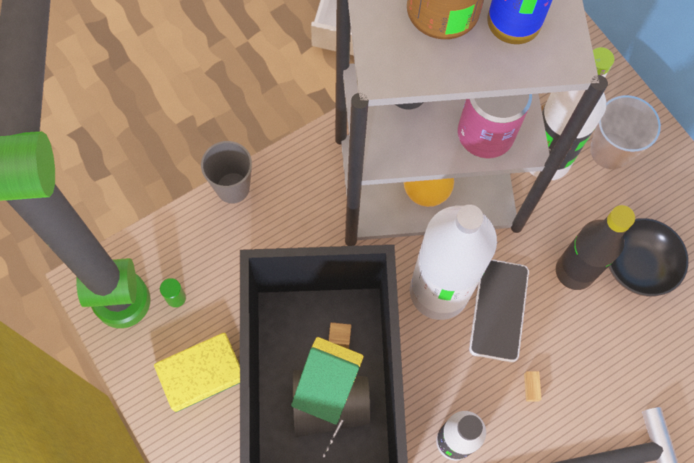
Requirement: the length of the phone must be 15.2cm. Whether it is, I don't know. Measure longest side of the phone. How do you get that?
Distance ≈ 131.4 cm
Opposite edges: (493, 358), (506, 262)
Span in the image = √((506 - 493)² + (358 - 262)²) = 97 px
Focal length ≈ 910 px
Physical span = distance × span in the image / focal length = 131.4 × 97 / 910 = 14.0 cm
